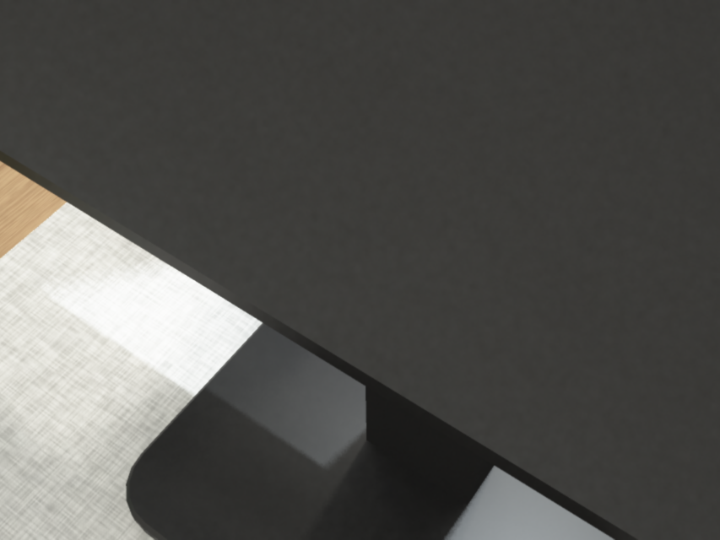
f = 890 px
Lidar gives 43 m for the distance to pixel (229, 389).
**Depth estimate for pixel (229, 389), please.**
Roughly 43 cm. The 43 m figure must have the wrong number or unit.

